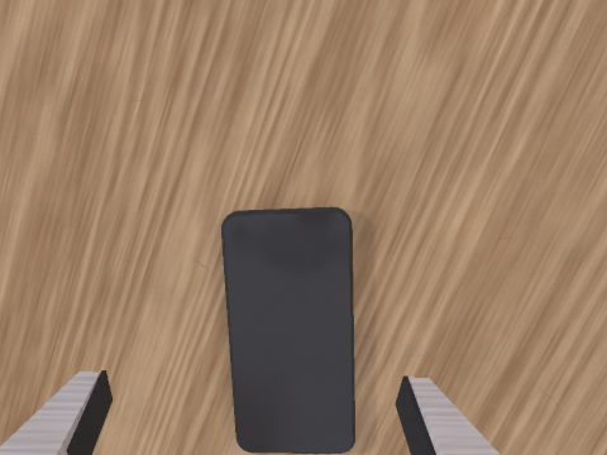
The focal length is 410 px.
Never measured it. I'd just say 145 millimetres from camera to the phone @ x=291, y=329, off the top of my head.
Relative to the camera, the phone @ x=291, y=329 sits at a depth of 236 millimetres.
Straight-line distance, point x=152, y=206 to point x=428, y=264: 163 millimetres.
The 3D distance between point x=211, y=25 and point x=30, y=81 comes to 108 millimetres.
